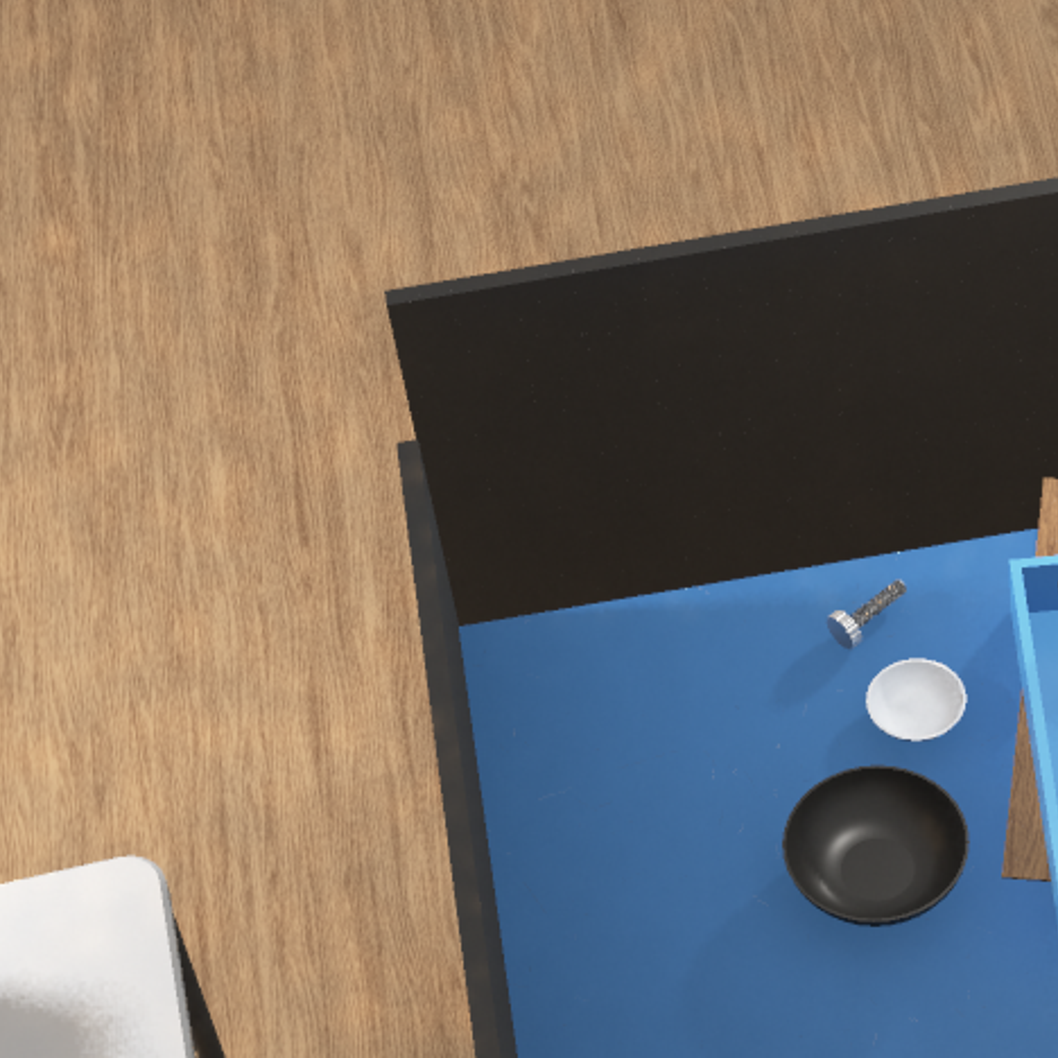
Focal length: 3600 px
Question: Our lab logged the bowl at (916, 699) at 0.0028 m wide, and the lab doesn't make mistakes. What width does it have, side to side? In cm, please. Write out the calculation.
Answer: 0.0028 m can't be right, so I'll go by the picture.
Distance from the camera: about 336.0 cm
Edges: (866, 699), (964, 699)
Apparent size = 964 - 866 = 98 px
Physical size = distance from the camera * apparent size / focal length = 336.0 * 98 / 3600 = 9.1 cm
